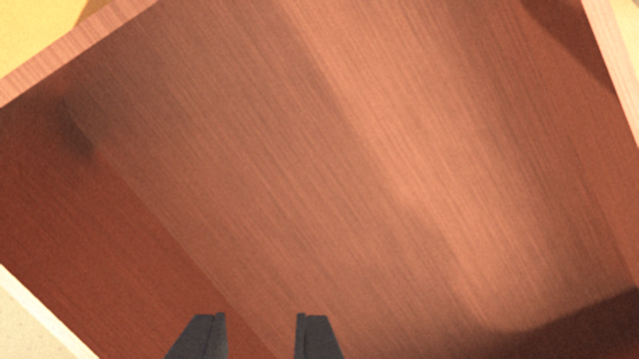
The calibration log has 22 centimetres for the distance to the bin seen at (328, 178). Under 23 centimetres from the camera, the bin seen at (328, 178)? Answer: yes
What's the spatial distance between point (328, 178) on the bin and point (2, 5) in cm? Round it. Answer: 13 centimetres
